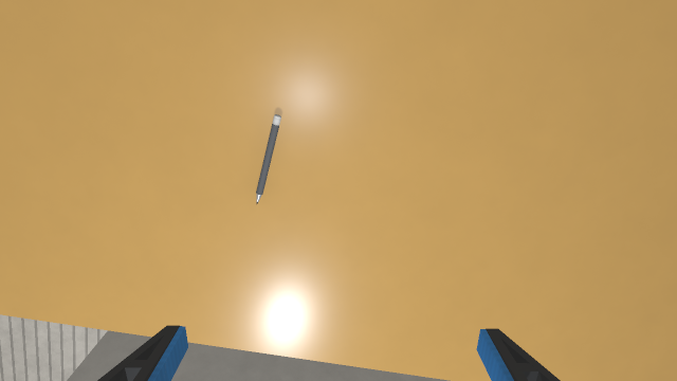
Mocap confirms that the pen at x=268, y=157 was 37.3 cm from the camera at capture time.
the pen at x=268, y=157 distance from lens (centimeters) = 37.3
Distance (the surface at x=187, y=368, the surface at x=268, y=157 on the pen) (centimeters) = 56.8
